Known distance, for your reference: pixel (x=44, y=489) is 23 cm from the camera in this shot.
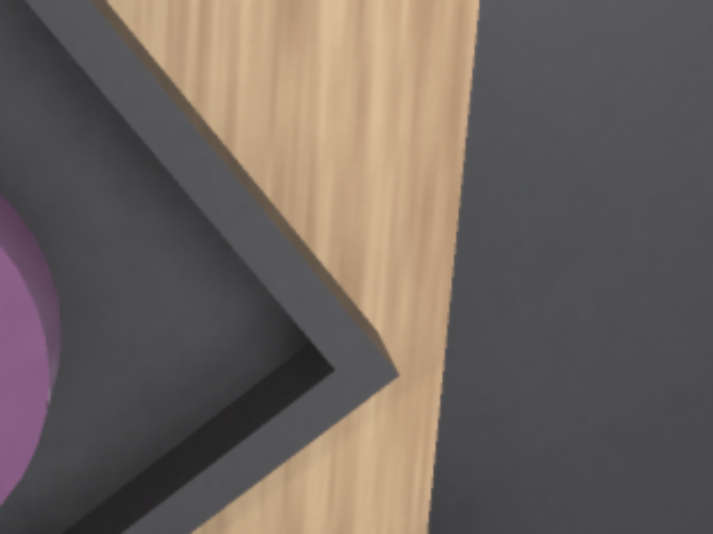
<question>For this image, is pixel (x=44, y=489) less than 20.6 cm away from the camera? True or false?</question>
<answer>false</answer>
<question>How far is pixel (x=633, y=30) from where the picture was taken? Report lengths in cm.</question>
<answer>22.7 cm</answer>
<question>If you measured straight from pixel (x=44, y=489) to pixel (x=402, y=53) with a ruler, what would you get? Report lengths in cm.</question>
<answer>10.3 cm</answer>
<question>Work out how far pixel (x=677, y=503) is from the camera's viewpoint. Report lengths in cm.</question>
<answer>25.3 cm</answer>
